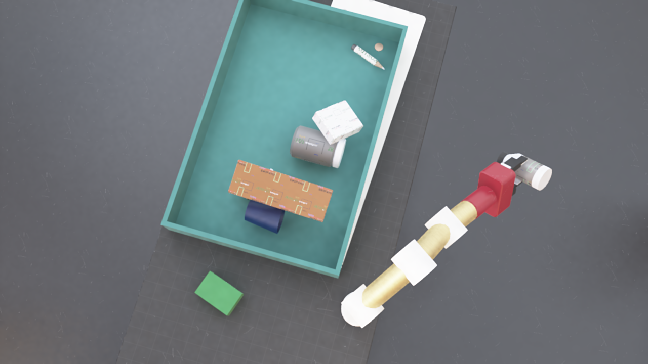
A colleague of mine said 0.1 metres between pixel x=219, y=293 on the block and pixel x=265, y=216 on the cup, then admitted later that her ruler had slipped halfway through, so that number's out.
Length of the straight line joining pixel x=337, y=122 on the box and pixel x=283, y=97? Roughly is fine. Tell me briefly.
Roughly 0.2 metres in a straight line.

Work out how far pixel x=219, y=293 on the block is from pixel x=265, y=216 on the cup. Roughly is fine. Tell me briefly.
0.2 metres or so.

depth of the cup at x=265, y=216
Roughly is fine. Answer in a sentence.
That's 1.4 metres.

